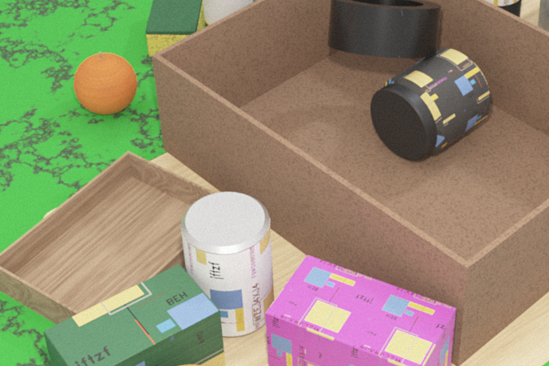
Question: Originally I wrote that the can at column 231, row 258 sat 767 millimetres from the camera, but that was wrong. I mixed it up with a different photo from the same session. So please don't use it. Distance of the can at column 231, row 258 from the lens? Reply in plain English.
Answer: About 955 millimetres.

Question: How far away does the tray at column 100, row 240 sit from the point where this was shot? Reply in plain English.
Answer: Looks like 1115 millimetres.

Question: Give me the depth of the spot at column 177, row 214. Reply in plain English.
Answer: It's roughly 1138 millimetres from the lens.

